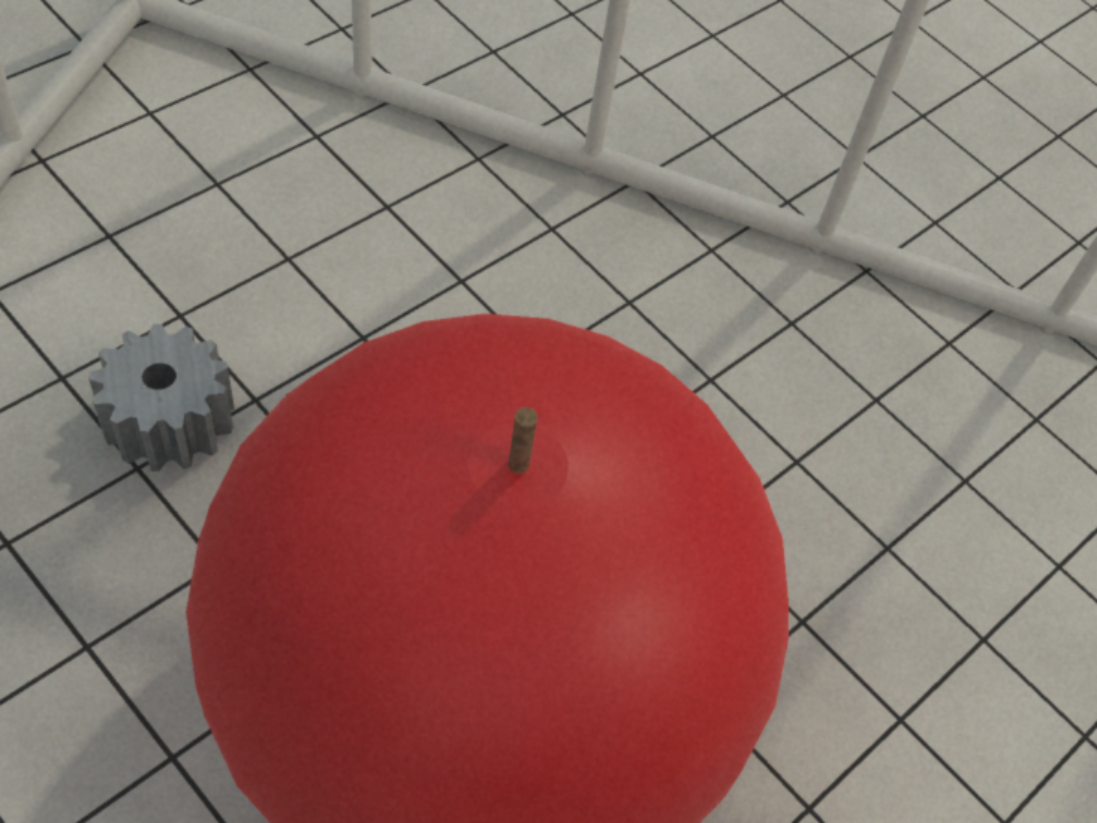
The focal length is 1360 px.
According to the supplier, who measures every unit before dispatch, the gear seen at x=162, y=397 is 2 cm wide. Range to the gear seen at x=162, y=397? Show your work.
Actual size ≈ 2.0 cm, as given
Edges: (96, 408), (229, 386)
Size in the image = √((229 - 96)² + (408 - 386)²) = 135 px
Distance from the camera = focal length · actual size / size in the image = 1360 · 2.0 / 135 = 20.1 cm
